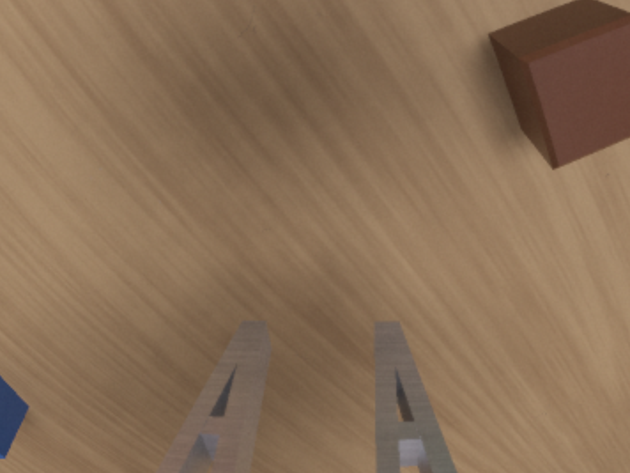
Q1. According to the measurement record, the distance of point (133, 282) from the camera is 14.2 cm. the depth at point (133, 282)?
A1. 14.2 cm.

